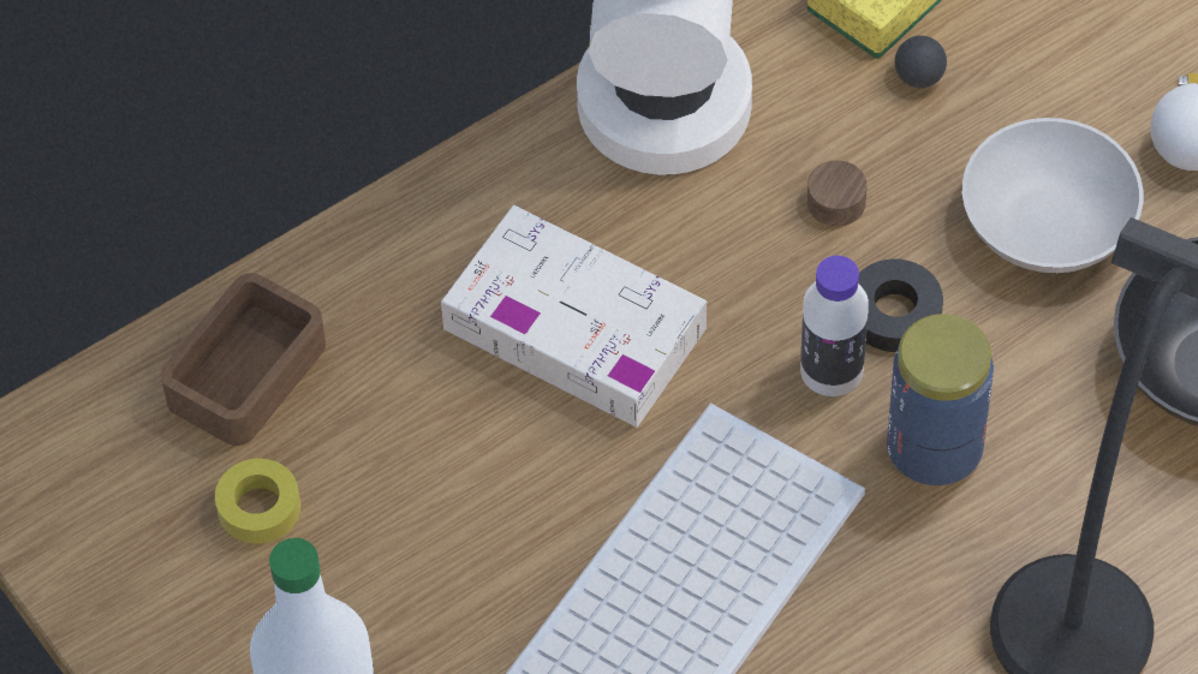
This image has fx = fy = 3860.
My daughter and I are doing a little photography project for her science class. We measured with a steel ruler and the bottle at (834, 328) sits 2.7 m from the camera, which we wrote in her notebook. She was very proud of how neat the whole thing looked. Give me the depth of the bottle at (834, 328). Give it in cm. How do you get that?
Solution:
Depth = 270.0 cm (given)
Answer: 270.0 cm
